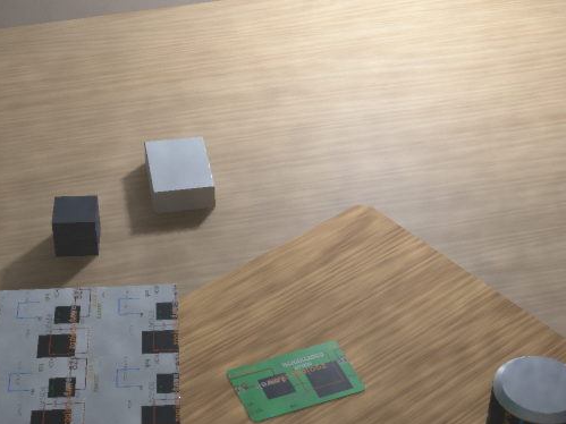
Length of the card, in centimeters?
8.5

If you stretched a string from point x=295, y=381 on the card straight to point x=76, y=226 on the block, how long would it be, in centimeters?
22

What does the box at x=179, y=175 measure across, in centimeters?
5.1

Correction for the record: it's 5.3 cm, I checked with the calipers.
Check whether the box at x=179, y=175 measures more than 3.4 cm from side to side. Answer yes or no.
Yes.

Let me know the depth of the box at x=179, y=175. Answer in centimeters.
112.6

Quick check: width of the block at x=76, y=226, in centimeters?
3.9

